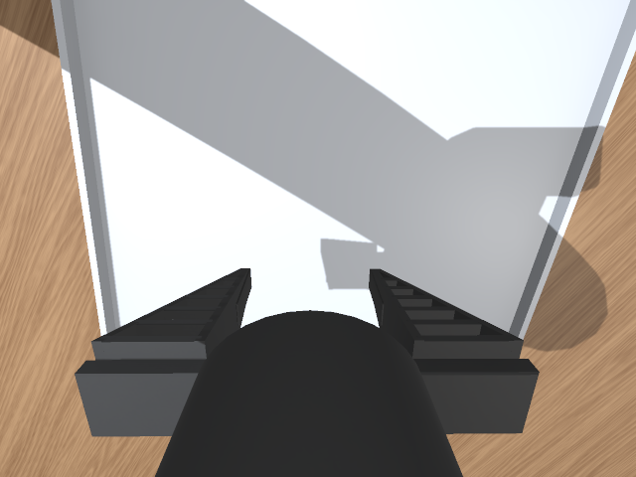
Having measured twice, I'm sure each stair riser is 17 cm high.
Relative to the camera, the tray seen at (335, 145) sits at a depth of 21.9 cm.
